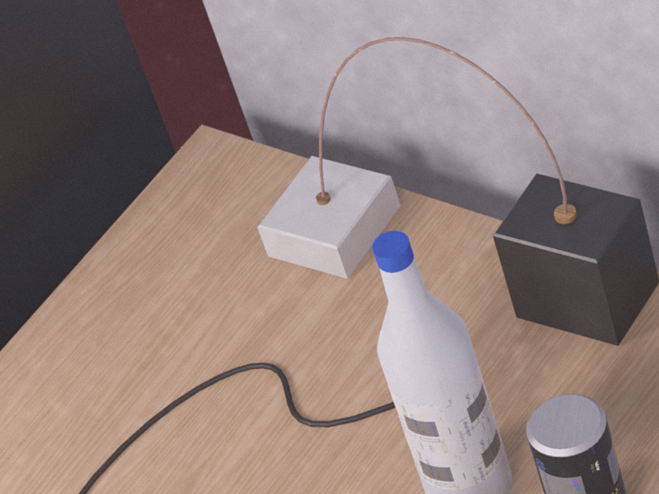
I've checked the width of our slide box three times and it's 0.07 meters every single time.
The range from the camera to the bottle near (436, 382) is 2.3 meters.
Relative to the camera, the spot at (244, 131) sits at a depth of 3.99 meters.
